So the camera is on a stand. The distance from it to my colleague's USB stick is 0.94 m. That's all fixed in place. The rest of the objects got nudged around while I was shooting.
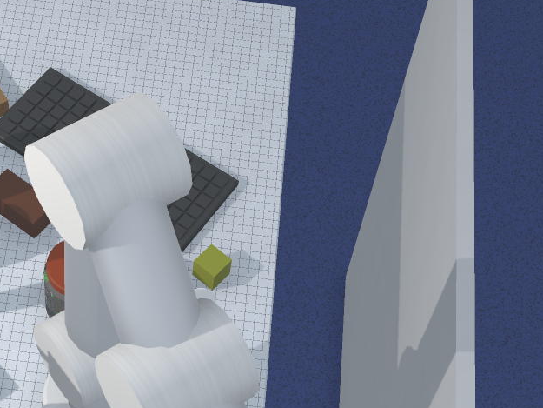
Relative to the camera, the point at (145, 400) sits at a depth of 1.2 m.
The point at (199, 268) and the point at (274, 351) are 0.83 m apart.
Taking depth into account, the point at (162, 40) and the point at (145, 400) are 0.86 m apart.
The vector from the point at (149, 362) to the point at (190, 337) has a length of 0.04 m.
